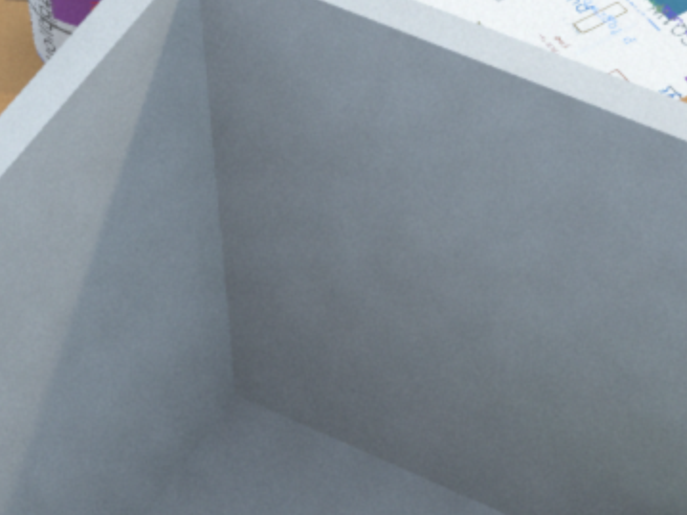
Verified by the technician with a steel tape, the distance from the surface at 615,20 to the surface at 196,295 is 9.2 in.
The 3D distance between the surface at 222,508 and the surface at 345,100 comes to 6.4 in.
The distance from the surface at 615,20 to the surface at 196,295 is 9.2 in.
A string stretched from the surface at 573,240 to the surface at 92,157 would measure 5 in.
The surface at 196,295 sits 32.3 in from the camera.
